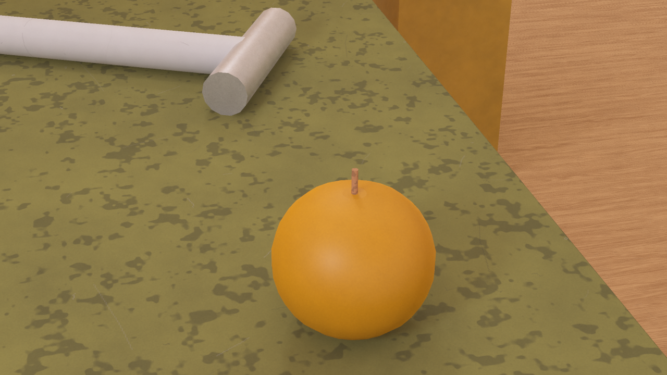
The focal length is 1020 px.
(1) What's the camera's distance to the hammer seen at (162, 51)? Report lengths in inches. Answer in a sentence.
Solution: Relative to the camera, the hammer seen at (162, 51) sits at a depth of 24.5 inches.
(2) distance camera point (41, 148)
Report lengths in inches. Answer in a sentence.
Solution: The z-distance from the camera to point (41, 148) is 21.6 inches.
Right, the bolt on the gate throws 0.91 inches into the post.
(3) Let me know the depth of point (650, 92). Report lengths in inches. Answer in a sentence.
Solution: The camera is separated from point (650, 92) by 94.3 inches.
